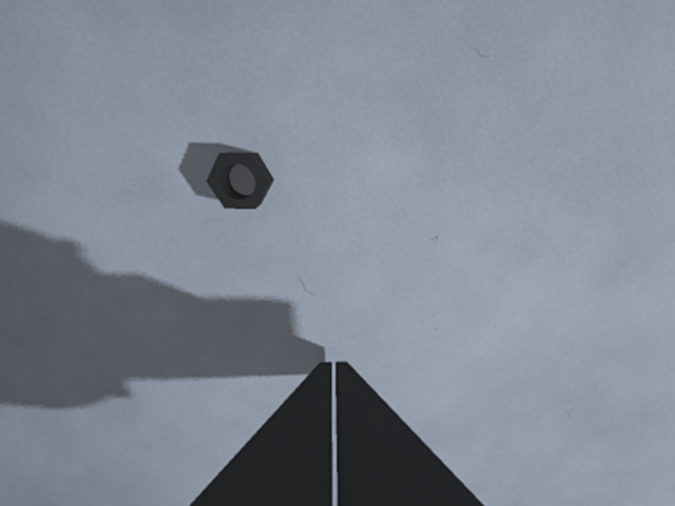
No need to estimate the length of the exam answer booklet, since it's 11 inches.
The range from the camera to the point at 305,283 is 3.5 inches.
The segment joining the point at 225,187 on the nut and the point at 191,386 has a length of 2.7 inches.
